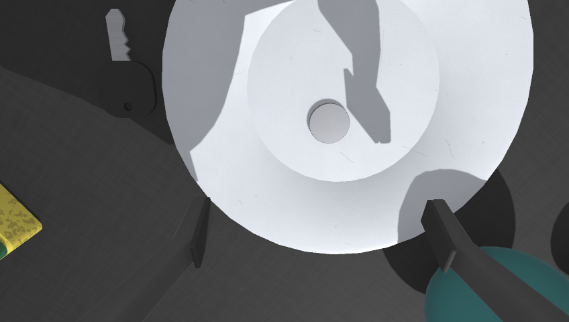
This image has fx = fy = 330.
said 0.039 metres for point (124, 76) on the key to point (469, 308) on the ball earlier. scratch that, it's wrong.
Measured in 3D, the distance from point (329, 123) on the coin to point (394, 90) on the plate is 0.033 metres.
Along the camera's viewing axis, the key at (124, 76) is 0.146 metres out.
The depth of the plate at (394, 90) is 0.149 metres.
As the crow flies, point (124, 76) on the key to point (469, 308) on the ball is 0.178 metres.
